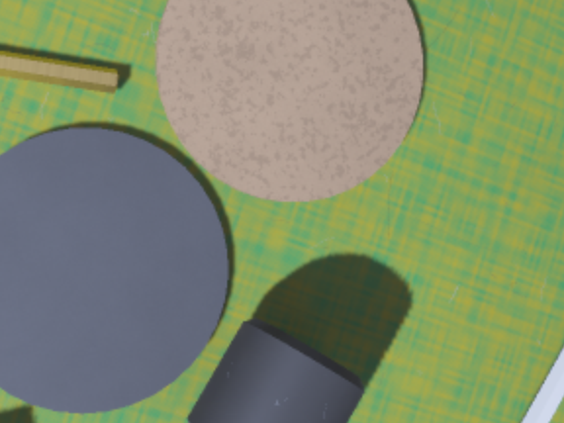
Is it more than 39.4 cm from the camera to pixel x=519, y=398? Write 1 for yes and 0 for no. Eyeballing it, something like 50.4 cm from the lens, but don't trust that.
0.
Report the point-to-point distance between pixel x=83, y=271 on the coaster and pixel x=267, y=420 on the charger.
7.4 cm.
